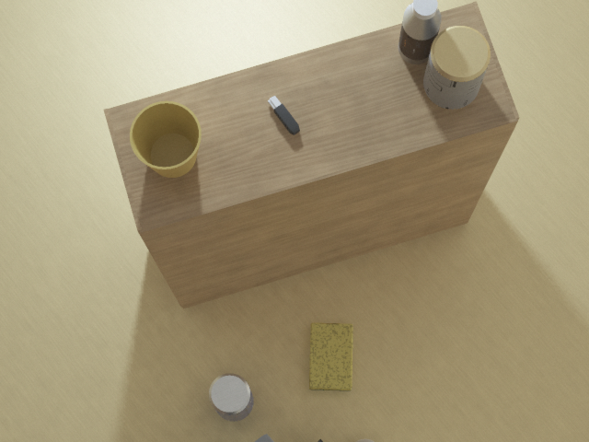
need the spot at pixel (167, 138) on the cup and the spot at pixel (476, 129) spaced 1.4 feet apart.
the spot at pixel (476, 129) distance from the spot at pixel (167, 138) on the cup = 1.3 feet.
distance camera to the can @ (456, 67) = 4.9 feet.
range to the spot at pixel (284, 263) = 6.6 feet.
